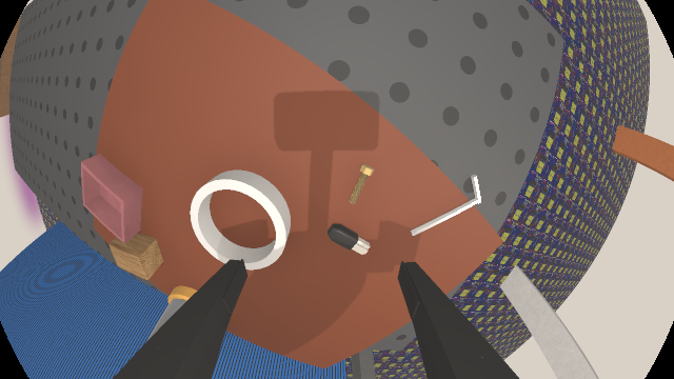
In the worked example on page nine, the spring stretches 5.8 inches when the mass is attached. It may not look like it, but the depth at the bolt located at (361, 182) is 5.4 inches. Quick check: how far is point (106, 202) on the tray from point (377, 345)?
13.5 inches.
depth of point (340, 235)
5.8 inches.
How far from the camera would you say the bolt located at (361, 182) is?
5.4 inches.
